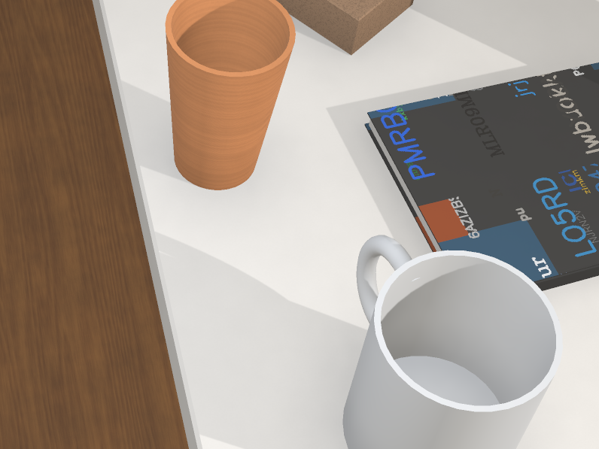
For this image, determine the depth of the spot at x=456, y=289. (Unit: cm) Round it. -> 66
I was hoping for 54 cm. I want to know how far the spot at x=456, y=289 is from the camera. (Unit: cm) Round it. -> 66
